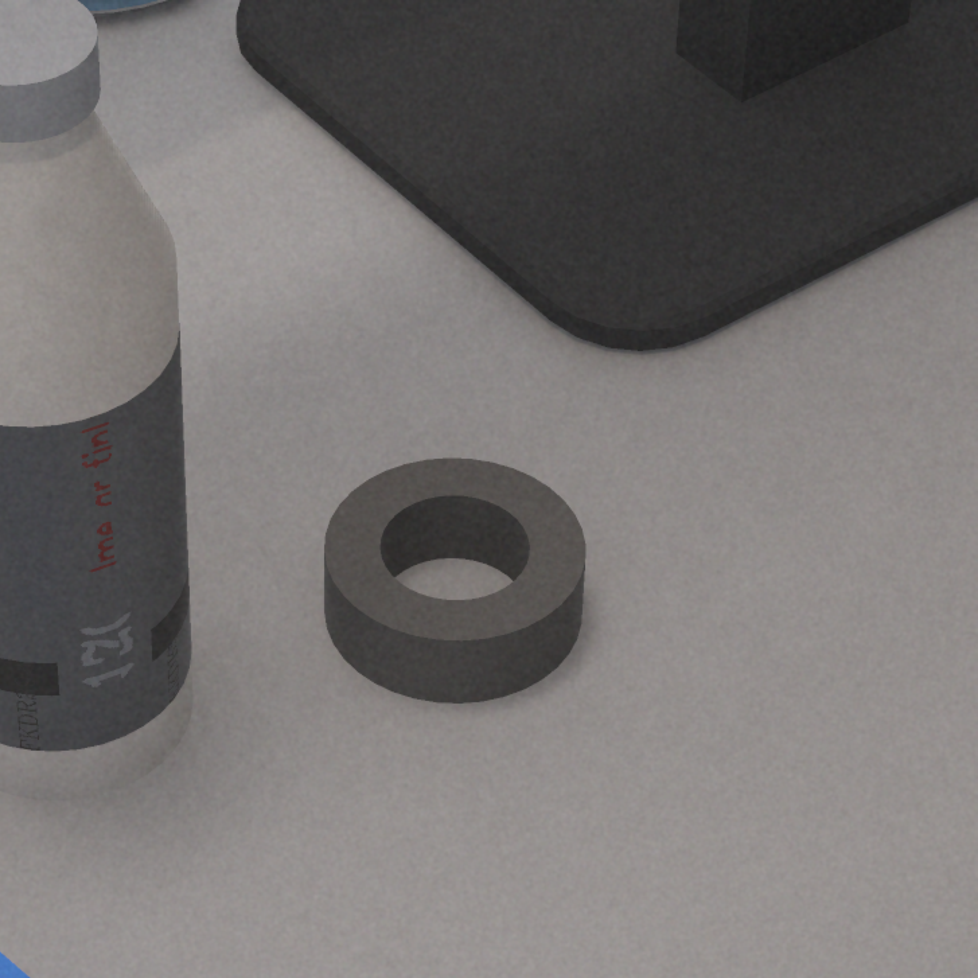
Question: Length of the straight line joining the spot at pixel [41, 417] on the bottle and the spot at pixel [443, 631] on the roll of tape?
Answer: ~0.121 meters.

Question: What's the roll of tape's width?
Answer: ~0.055 meters.

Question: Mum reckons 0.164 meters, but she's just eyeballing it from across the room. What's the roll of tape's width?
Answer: ~0.055 meters.

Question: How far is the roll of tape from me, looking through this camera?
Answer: ~0.82 meters.

